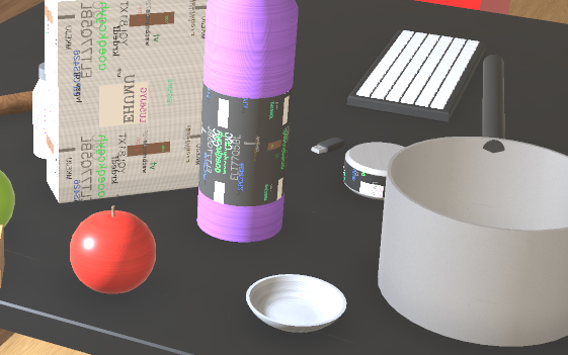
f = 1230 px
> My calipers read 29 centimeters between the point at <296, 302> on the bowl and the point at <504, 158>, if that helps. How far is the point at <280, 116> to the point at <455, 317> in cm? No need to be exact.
around 28 centimeters
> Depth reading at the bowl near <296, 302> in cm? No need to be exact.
around 124 centimeters
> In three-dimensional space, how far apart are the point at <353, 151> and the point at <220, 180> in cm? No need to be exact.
around 24 centimeters
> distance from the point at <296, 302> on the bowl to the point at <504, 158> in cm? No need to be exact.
29 centimeters
